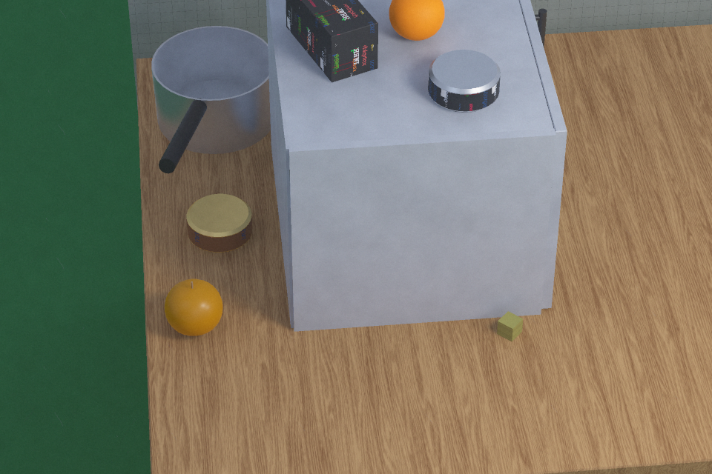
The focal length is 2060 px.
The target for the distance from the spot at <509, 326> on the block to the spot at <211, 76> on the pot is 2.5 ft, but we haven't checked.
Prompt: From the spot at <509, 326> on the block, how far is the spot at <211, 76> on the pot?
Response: 2.2 ft

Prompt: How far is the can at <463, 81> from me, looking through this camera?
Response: 7.9 ft

